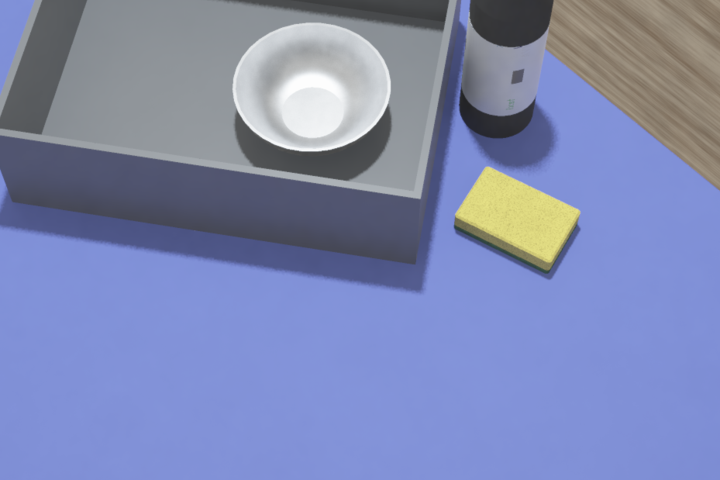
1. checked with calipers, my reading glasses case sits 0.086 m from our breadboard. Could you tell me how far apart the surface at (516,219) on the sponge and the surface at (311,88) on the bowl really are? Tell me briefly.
0.26 m or so.
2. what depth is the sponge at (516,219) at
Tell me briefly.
Roughly 1.43 m from the viewpoint.
